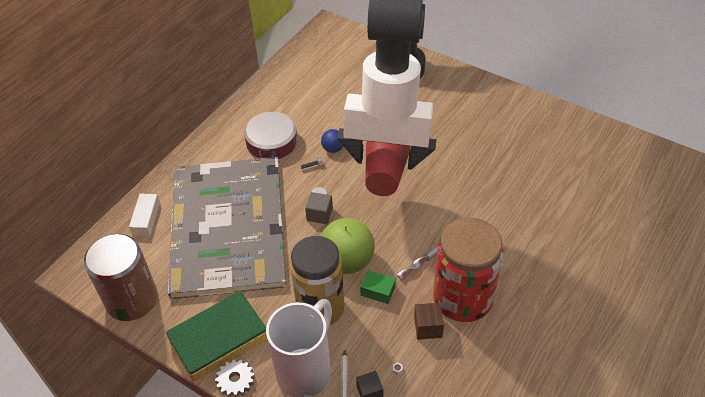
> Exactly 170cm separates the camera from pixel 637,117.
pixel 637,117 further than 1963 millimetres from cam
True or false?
false
